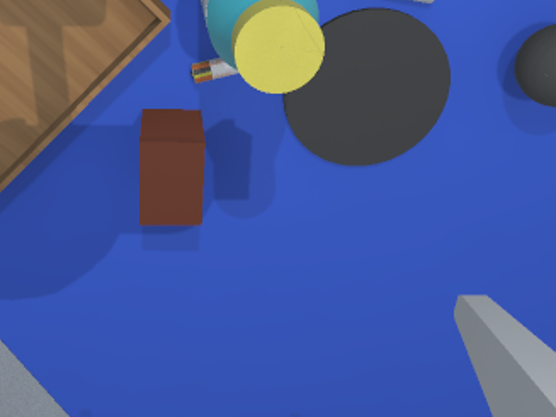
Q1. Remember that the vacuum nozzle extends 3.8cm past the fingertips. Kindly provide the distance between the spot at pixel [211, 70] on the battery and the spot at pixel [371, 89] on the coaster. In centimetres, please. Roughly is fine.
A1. 9cm.

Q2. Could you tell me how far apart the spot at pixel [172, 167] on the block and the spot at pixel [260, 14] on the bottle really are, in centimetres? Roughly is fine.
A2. 13cm.

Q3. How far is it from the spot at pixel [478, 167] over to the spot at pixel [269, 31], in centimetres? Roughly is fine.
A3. 23cm.

